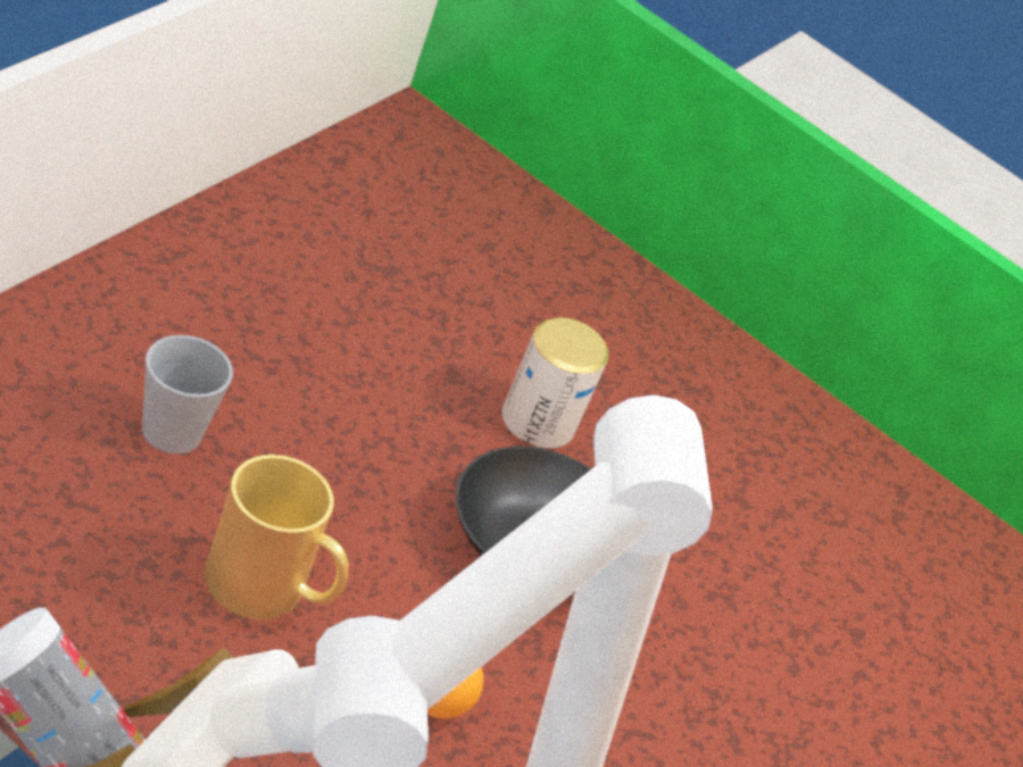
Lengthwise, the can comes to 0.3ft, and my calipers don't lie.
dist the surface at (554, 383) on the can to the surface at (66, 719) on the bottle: 1.8ft
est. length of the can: 0.3ft
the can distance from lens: 4.9ft
